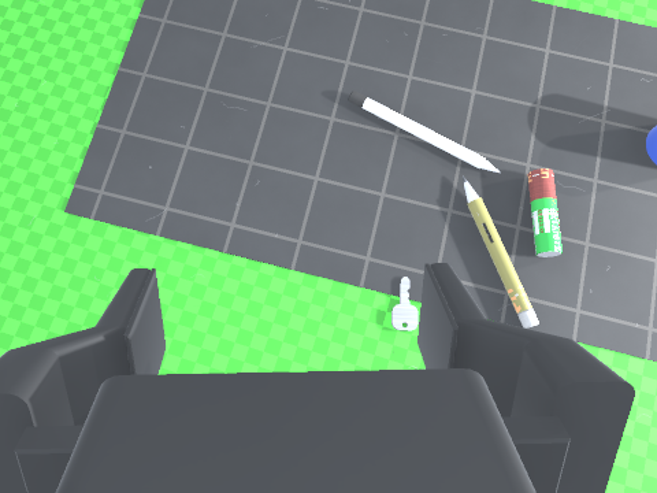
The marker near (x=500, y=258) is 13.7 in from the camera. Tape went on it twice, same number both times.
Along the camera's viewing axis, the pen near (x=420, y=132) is 14.5 in out.
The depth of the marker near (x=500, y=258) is 13.7 in.
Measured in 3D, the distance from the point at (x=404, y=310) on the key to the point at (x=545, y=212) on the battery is 3.9 in.
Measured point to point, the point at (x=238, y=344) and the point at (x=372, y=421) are 11.2 in apart.
